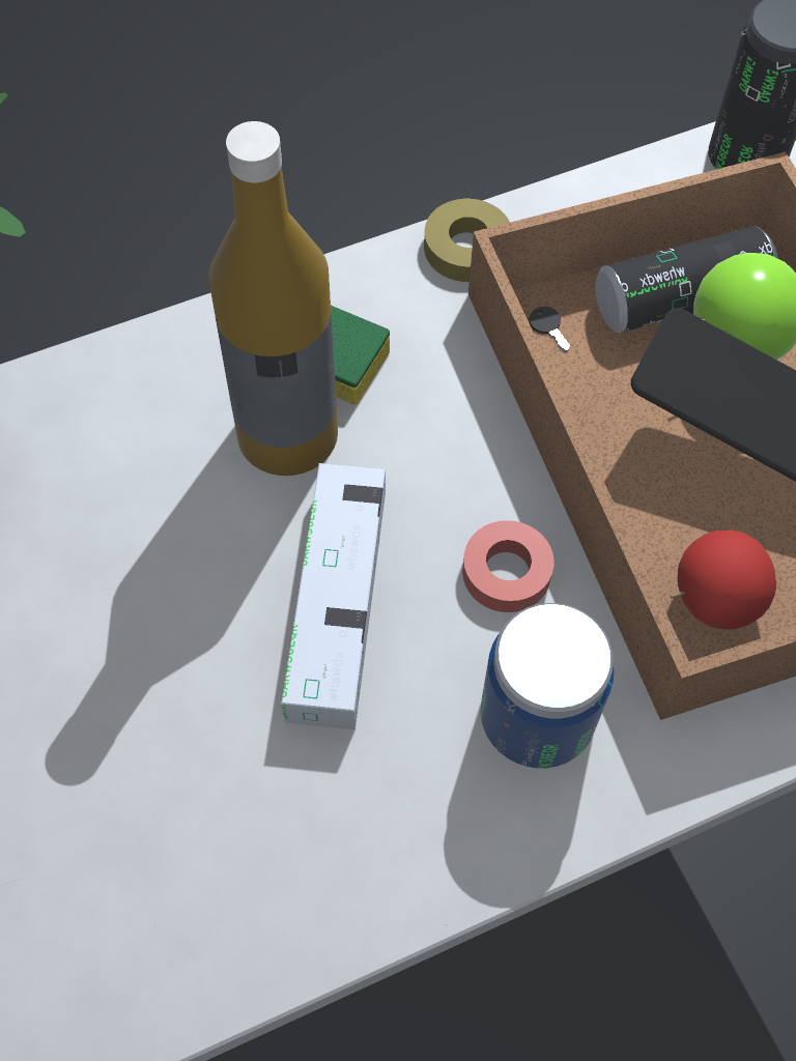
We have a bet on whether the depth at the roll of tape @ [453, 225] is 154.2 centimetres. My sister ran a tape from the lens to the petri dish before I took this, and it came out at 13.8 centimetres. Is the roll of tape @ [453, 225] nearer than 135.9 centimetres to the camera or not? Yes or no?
yes
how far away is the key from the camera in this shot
105.7 centimetres
